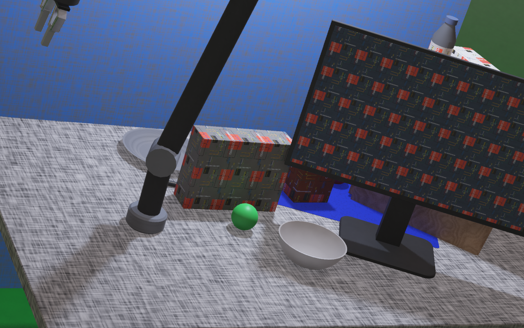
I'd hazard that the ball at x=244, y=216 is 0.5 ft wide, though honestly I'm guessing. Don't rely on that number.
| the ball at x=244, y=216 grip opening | 0.2 ft |
